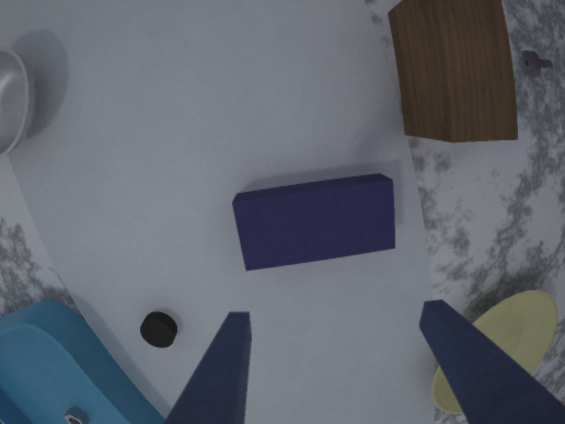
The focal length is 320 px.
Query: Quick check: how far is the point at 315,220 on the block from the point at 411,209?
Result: 7.3 cm
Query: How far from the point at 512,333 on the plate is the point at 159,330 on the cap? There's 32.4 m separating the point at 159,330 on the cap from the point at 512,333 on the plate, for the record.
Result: Roughly 32.4 cm. The 32.4 m figure must have the wrong number or unit.
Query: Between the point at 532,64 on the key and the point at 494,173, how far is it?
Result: 9.6 cm
